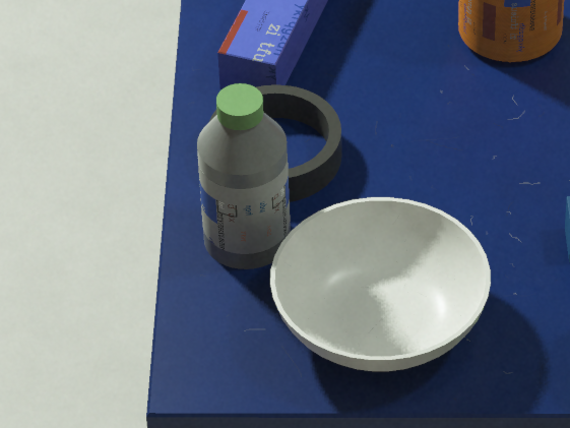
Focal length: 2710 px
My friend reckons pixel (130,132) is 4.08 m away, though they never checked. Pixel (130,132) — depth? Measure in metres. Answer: 3.21 metres.
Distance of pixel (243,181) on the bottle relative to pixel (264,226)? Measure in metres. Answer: 0.05 metres.
